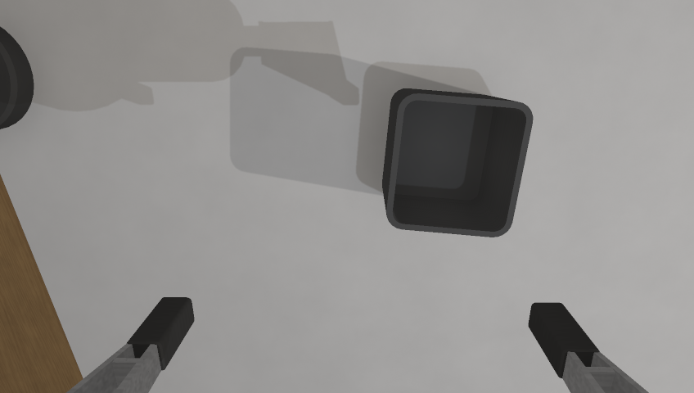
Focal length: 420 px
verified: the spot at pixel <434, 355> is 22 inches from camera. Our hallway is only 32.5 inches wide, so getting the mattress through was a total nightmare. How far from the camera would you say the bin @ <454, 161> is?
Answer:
18.9 inches
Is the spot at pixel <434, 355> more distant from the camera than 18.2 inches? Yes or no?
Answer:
Yes
